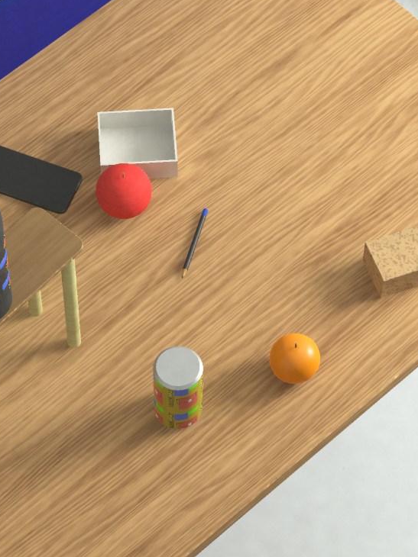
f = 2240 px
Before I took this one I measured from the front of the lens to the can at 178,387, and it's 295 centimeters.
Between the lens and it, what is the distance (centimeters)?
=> 295 centimeters.
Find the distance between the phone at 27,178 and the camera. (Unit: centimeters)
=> 325 centimeters.
